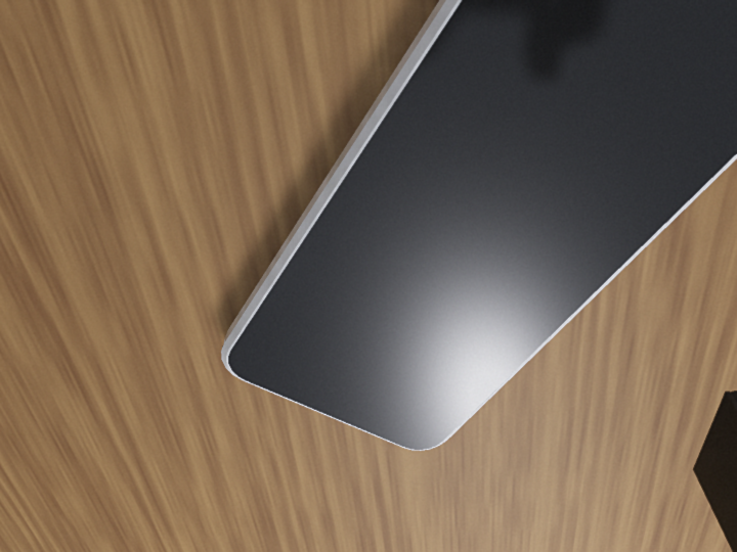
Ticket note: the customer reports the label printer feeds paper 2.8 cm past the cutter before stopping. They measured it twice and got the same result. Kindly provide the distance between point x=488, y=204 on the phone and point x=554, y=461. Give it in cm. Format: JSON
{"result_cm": 9.9}
